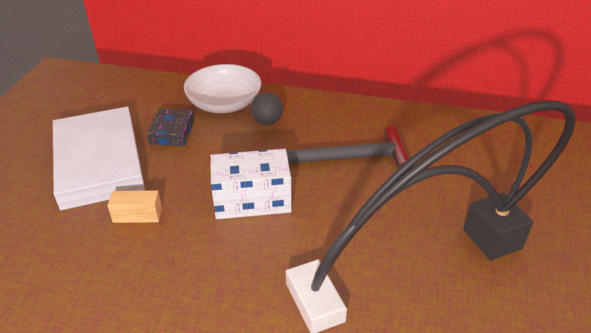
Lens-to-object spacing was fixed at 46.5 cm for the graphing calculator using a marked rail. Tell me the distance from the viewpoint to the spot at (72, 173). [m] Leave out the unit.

0.976

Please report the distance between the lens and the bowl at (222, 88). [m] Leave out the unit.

1.244

